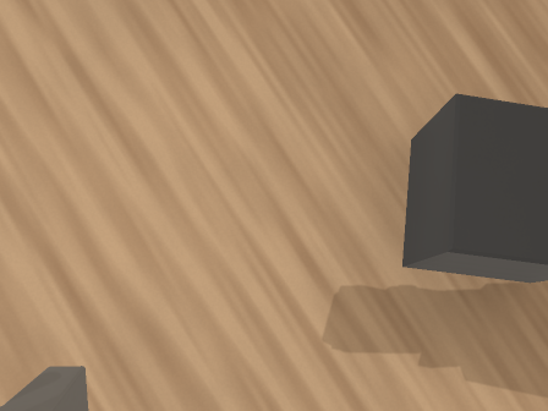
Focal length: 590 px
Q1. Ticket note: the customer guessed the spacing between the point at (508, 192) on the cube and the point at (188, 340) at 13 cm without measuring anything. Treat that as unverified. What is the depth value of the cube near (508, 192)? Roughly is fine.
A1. 16 cm

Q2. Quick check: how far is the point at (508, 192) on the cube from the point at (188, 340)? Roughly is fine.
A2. 11 cm

